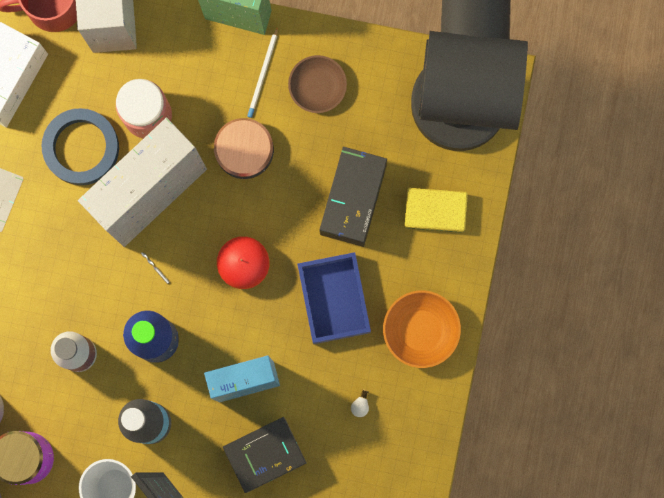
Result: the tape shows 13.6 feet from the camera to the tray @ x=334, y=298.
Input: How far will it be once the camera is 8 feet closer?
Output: 5.6 feet.
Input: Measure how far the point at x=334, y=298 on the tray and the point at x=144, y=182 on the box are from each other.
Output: 1.6 feet.
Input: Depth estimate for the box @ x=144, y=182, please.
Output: 12.8 feet.
